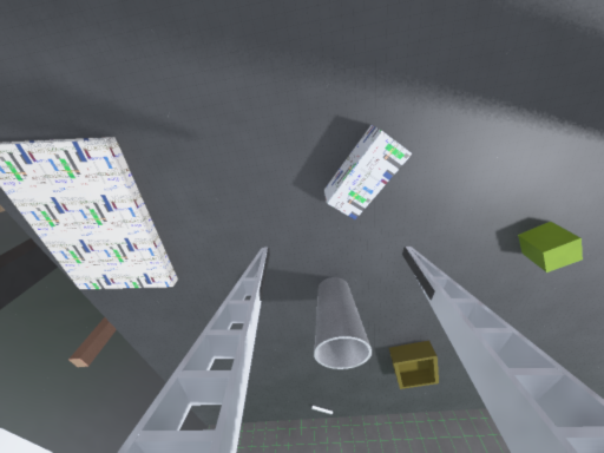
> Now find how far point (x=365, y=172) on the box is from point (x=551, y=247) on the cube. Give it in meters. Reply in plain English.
approx 0.25 m
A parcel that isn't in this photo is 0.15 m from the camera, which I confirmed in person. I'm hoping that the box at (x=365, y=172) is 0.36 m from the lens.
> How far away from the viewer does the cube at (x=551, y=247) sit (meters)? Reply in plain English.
0.27 m.
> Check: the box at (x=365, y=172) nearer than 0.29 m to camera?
yes
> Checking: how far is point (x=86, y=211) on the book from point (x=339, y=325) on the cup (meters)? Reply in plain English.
~0.32 m
